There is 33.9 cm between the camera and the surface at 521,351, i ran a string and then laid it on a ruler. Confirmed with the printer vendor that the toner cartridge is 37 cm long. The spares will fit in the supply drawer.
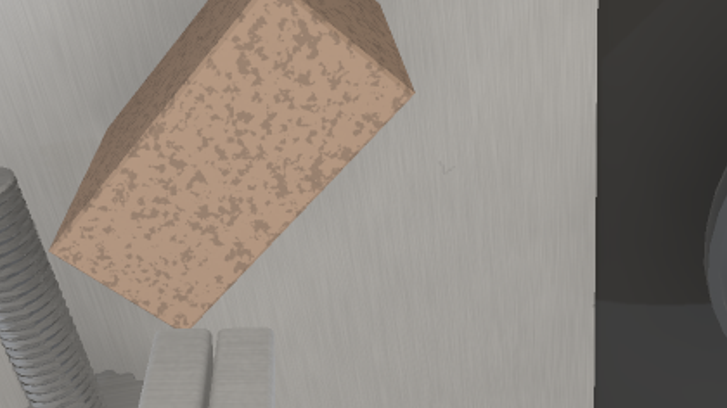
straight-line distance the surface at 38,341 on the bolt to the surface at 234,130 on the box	12.8 cm
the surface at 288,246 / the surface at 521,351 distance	11.1 cm
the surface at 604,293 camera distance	33 cm
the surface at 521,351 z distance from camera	33.9 cm
